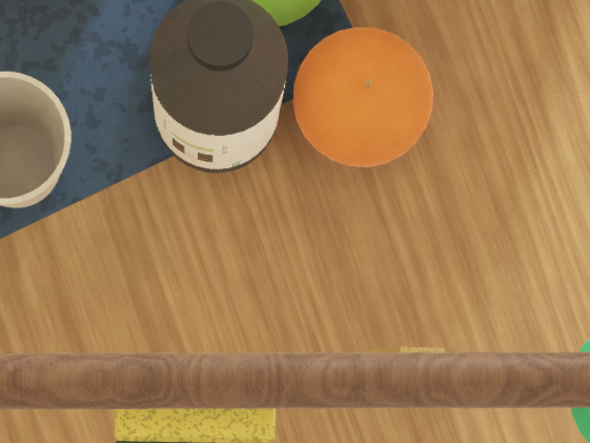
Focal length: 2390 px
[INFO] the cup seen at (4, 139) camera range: 1279mm.
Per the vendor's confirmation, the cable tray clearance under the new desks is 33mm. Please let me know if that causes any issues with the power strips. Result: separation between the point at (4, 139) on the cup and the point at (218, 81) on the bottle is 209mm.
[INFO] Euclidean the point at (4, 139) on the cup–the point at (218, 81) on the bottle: 209mm.
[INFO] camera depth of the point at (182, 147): 1233mm.
